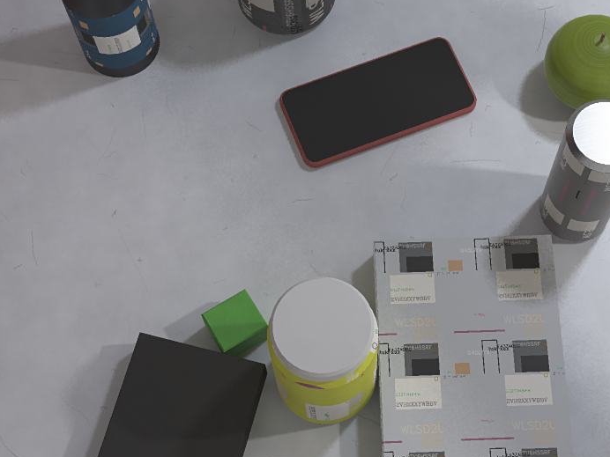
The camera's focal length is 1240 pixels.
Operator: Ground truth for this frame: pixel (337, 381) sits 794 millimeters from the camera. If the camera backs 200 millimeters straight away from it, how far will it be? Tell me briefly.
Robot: Going by the figure you gave, it's 994 millimeters.
